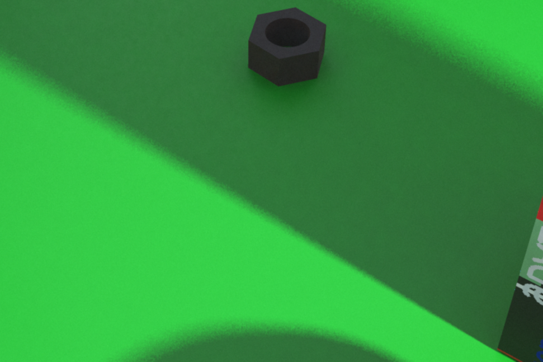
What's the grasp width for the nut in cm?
2 cm.
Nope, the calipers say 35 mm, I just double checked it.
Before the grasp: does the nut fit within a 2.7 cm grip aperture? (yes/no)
No.
